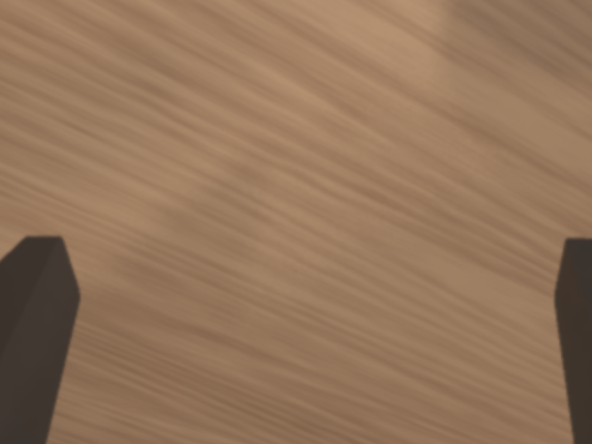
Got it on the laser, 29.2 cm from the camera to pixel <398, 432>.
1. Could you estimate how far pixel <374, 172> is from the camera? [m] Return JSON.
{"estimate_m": 0.218}
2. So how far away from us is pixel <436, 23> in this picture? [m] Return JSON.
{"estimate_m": 0.188}
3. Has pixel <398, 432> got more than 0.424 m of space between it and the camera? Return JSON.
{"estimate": false}
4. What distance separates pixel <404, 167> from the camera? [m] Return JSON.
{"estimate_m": 0.216}
